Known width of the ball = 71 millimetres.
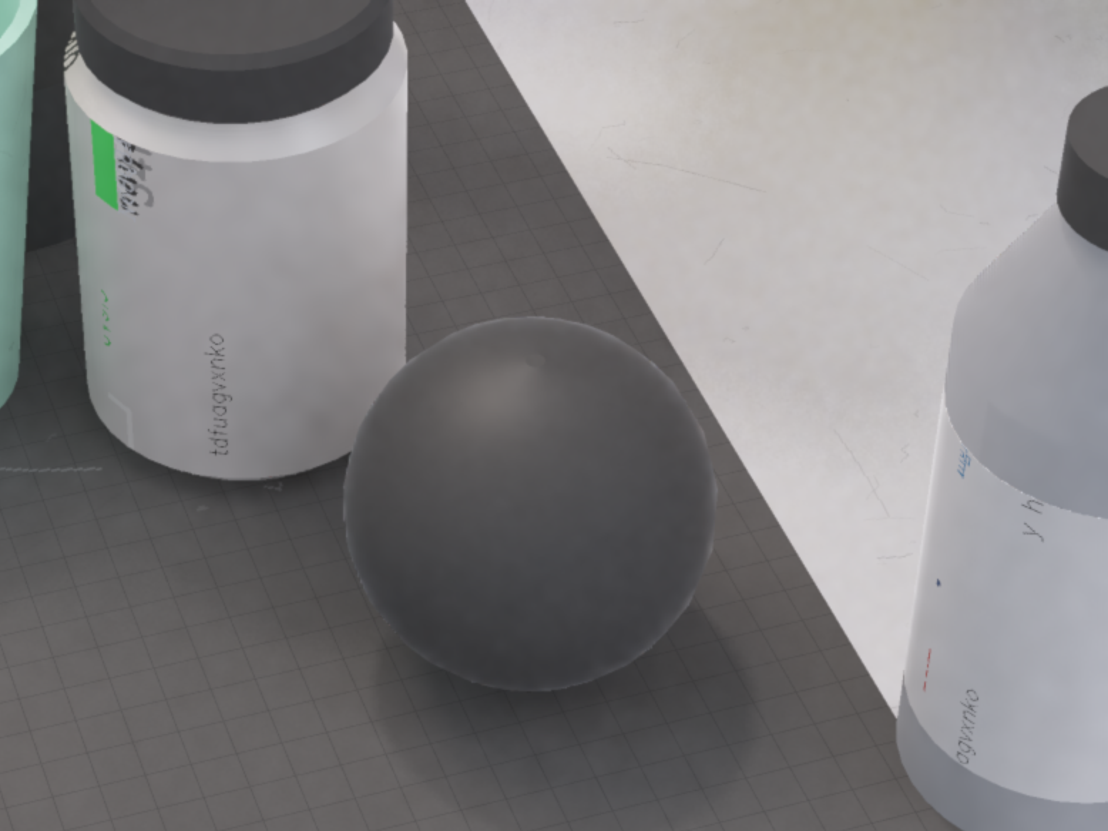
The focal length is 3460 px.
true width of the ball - 71 millimetres
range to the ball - 638 millimetres
